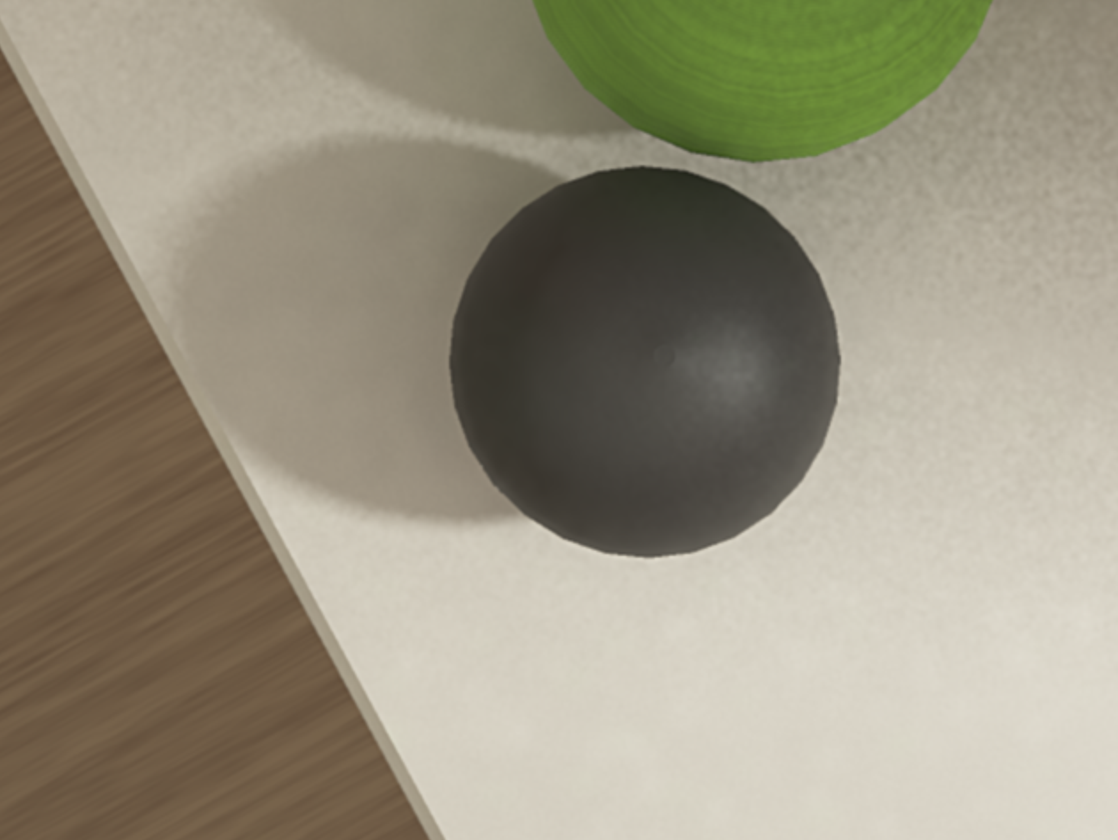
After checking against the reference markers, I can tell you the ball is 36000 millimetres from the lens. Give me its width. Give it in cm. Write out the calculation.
36000 millimetres can't be right, so I'll go by the picture.
Depth ≈ 30.0 cm
Endpoints: (507, 224), (783, 500)
Span in the image = sqrt((783 - 507)^2 + (500 - 224)^2) = 390 px
Focal length ≈ 2420 px
Real span = depth * span in the image / focal length = 30.0 * 390 / 2420 = 4.8 cm
